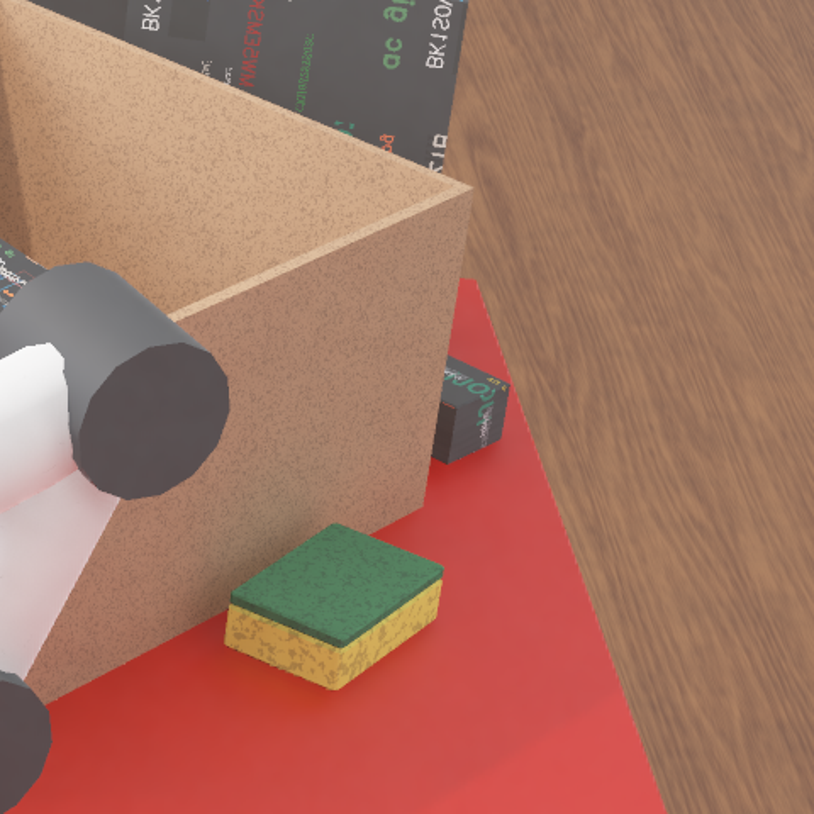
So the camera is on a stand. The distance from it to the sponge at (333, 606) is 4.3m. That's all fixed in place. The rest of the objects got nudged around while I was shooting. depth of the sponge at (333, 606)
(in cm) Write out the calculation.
Depth ≈ 430.0 cm (from the question)
So the depth is 430.0 cm.
